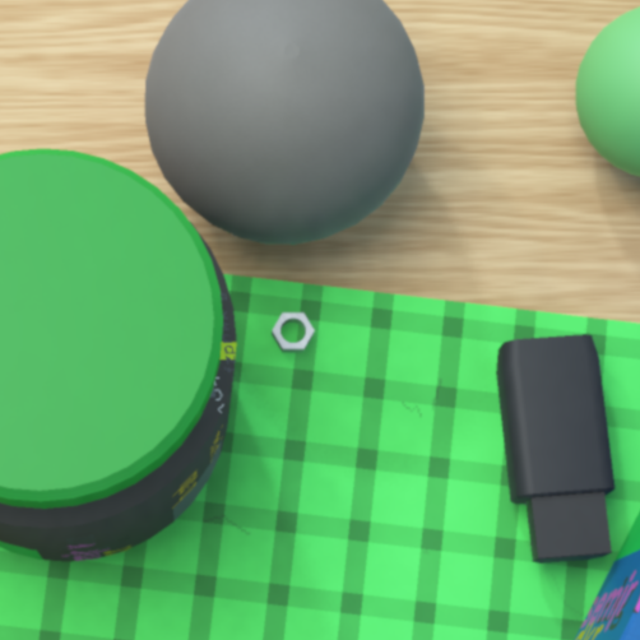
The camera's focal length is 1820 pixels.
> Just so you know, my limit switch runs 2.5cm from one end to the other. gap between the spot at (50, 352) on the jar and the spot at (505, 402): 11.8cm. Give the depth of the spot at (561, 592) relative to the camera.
40.3cm
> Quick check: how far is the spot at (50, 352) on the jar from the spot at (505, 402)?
11.8cm
